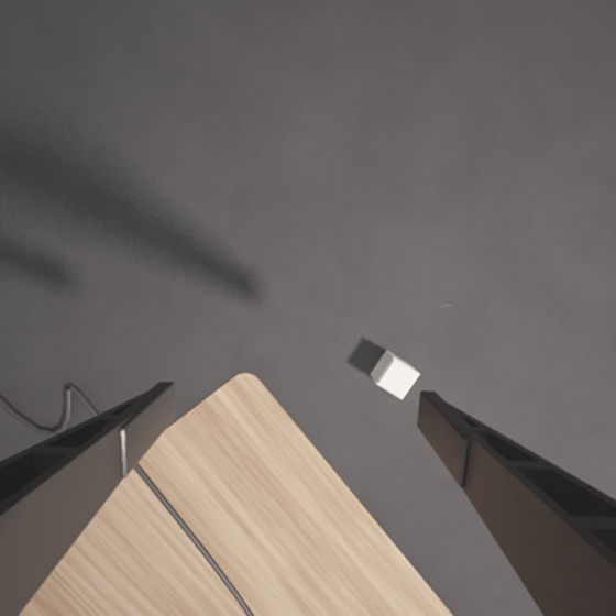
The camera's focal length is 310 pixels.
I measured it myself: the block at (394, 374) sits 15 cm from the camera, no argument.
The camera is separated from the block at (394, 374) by 15 cm.
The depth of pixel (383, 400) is 16.8 cm.
